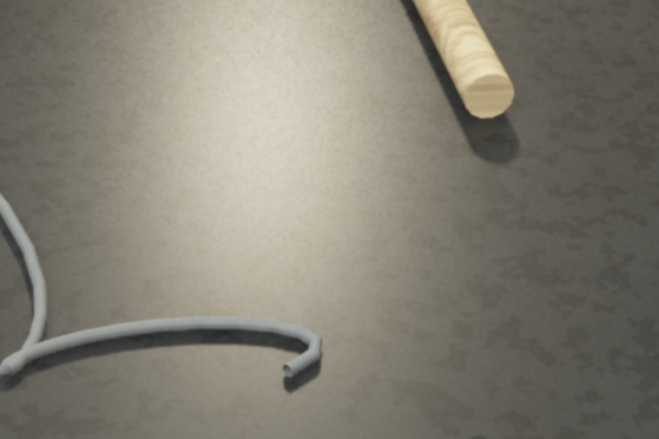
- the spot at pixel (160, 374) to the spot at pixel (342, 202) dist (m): 0.144
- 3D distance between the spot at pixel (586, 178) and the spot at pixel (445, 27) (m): 0.124
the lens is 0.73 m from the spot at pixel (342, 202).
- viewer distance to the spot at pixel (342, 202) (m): 0.73
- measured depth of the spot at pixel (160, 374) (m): 0.626
